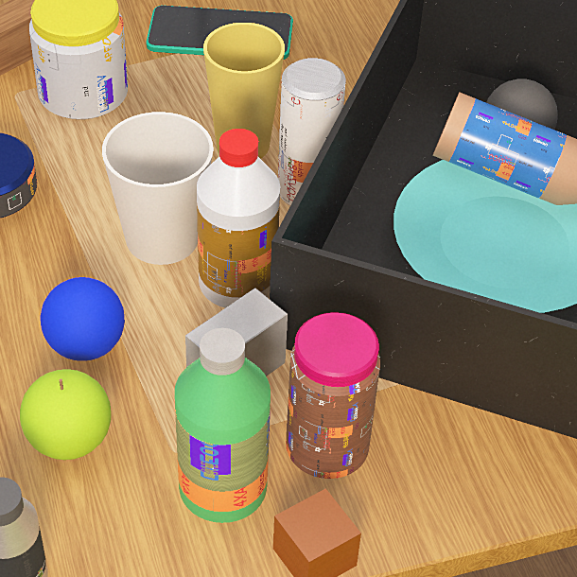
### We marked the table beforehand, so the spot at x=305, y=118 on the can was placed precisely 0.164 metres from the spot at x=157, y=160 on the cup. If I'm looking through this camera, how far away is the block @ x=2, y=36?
1.596 metres

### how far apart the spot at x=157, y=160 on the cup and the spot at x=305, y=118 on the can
0.164 metres

